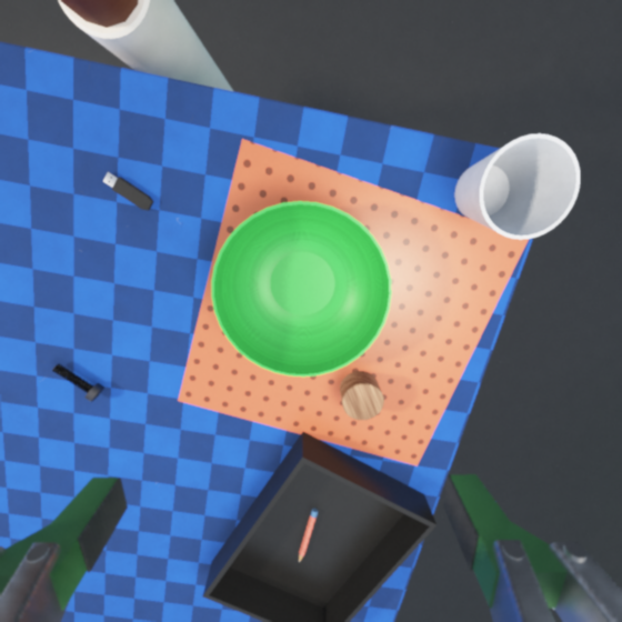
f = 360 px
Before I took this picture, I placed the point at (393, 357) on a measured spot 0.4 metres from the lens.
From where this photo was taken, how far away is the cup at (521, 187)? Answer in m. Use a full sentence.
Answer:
The distance from the camera to the cup at (521, 187) is 0.33 metres.
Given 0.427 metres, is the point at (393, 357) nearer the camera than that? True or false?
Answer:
true
